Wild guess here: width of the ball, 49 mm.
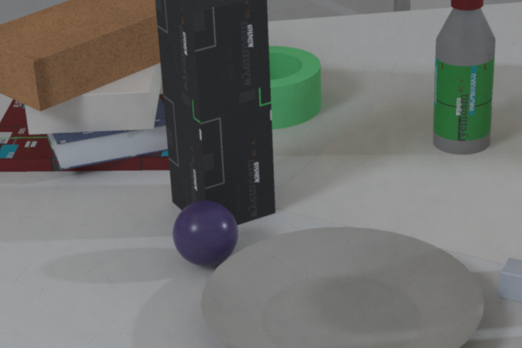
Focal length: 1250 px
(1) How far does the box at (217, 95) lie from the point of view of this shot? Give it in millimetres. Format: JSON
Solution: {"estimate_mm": 1075}
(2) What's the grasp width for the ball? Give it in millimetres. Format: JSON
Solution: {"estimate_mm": 55}
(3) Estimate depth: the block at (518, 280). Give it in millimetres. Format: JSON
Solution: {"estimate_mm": 990}
